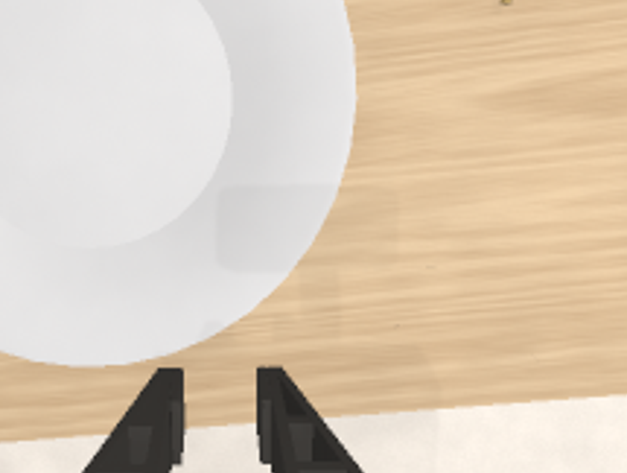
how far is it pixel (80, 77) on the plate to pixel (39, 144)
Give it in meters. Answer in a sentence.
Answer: I'd say 0.031 m.
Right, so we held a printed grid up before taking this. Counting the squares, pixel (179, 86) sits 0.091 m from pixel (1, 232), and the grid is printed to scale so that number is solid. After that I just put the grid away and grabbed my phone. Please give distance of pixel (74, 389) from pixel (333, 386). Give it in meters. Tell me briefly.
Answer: 0.108 m
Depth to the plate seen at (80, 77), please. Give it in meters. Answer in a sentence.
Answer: The depth is 0.202 m.
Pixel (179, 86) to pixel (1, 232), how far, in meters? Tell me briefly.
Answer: From what you told me, 0.091 m.
